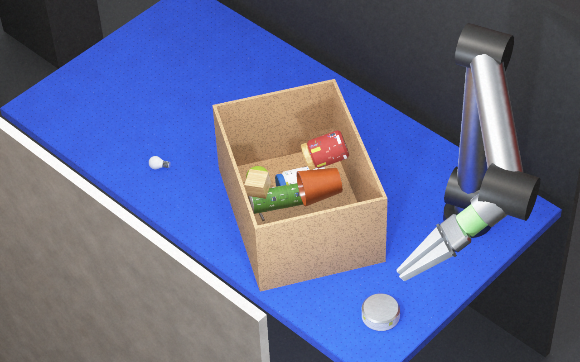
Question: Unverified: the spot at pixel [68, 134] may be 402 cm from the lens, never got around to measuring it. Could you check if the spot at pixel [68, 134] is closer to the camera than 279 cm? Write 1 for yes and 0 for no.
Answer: 0

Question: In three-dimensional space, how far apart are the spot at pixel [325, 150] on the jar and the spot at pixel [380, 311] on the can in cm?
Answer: ~39 cm

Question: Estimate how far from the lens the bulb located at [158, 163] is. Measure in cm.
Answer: ~339 cm

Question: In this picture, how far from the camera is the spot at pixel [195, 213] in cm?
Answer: ~331 cm

